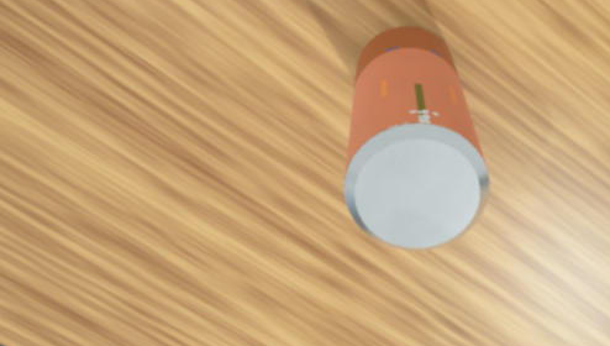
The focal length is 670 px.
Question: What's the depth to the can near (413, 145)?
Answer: It's roughly 9 inches from the lens.

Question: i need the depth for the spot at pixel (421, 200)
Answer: Maybe 9.4 inches.

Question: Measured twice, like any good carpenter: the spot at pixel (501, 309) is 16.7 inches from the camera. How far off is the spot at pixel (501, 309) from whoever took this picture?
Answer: That's given as 16.7 inches.

